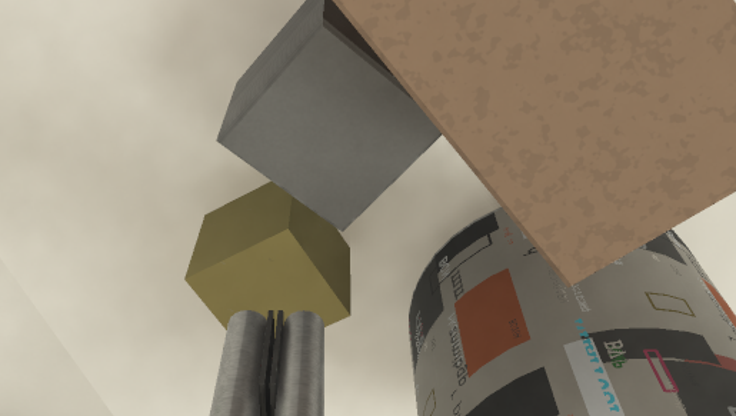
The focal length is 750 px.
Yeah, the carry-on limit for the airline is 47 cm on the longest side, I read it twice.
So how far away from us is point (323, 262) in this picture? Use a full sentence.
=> Measured from the camera, point (323, 262) is 16.7 cm away.
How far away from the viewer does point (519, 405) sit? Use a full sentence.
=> The z-distance from the camera to point (519, 405) is 13.2 cm.
